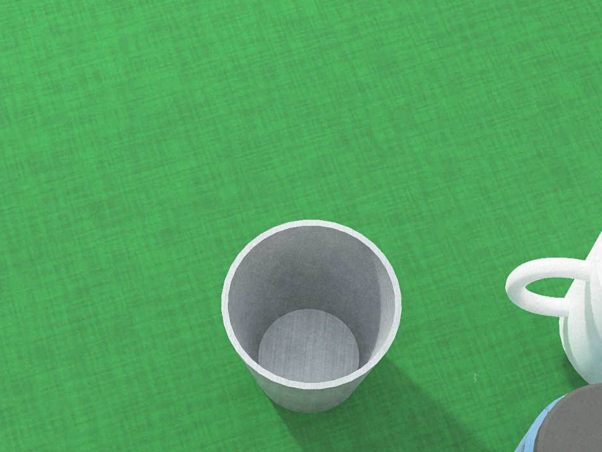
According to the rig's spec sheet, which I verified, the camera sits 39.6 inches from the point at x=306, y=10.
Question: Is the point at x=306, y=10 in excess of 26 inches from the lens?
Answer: yes

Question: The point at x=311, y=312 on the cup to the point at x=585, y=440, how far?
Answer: Straight line: 9.4 inches.

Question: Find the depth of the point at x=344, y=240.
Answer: That's 32.1 inches.

